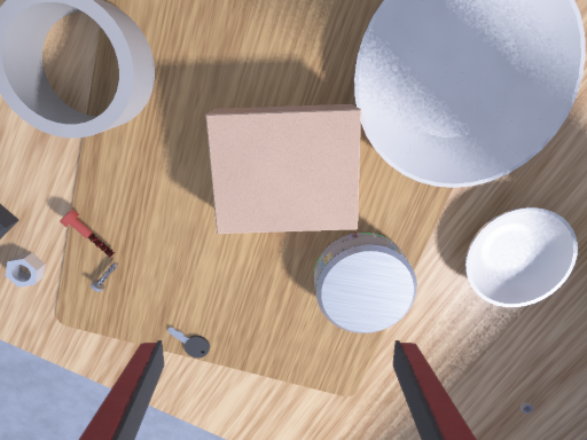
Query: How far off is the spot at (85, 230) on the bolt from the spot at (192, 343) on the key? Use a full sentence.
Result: The direct distance between the spot at (192, 343) on the key and the spot at (85, 230) on the bolt works out to 14.4cm.
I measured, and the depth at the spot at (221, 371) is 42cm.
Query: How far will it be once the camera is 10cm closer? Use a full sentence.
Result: Going by the figure you gave, it's 32cm.
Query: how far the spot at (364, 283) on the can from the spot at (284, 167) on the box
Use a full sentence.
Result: A straight line from the spot at (364, 283) on the can to the spot at (284, 167) on the box would be 12cm long.
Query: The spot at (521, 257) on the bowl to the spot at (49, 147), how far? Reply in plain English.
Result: Straight-line distance, the spot at (521, 257) on the bowl to the spot at (49, 147): 41.9cm.
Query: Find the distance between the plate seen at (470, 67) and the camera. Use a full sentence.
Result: In camera coordinates, the plate seen at (470, 67) has a depth of 31.7cm.
